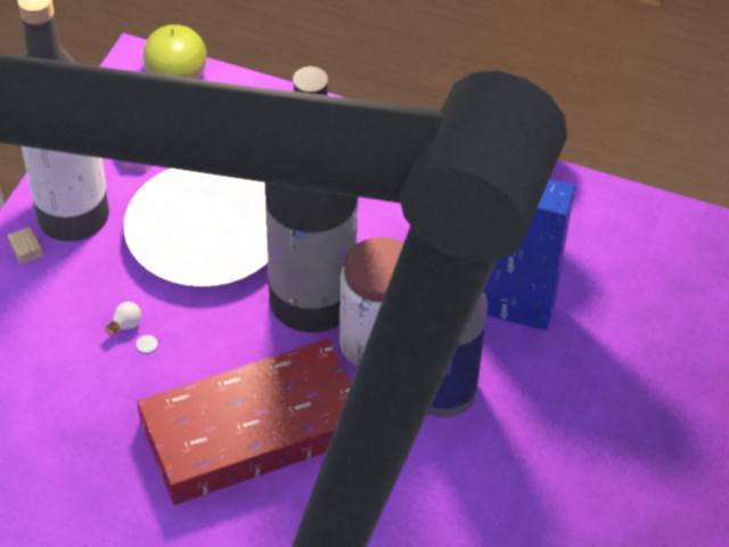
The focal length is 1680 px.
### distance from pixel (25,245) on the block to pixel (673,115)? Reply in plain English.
The distance from pixel (25,245) on the block to pixel (673,115) is 174.5 cm.

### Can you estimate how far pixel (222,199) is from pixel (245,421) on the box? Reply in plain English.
A string stretched from pixel (245,421) on the box to pixel (222,199) would measure 30.4 cm.

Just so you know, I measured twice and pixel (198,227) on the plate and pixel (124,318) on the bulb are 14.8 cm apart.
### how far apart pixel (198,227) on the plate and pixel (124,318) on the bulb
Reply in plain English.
Straight-line distance, pixel (198,227) on the plate to pixel (124,318) on the bulb: 14.8 cm.

